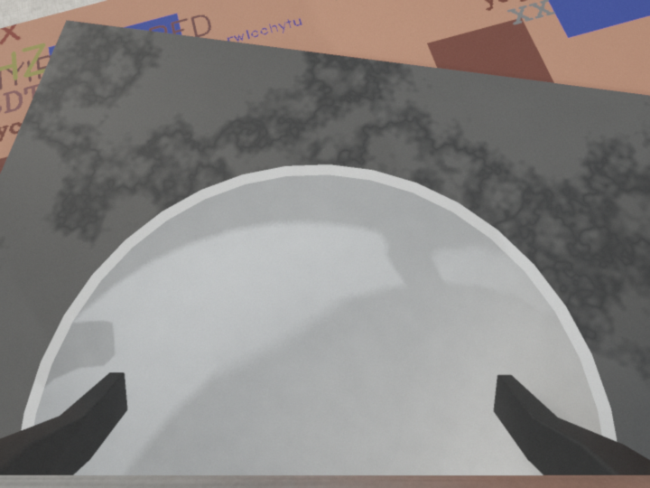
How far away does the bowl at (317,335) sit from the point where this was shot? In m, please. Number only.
0.145
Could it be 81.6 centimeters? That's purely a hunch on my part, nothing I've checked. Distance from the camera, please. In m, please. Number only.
0.145
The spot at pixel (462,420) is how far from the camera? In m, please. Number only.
0.13
